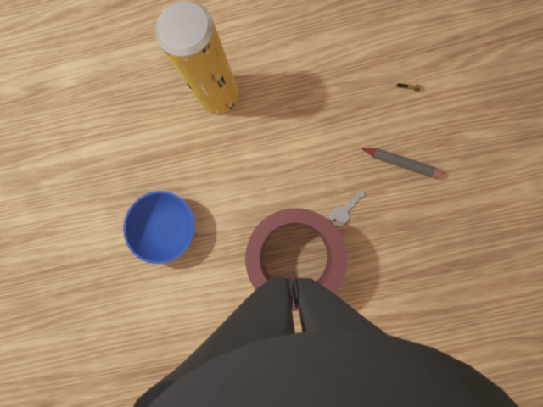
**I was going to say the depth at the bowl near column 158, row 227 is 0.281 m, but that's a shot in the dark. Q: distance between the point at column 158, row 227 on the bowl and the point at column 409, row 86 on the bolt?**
About 0.356 m.

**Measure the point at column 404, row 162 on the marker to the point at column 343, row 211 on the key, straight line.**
About 0.092 m.

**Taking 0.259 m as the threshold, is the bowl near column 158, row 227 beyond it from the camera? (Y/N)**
Y.

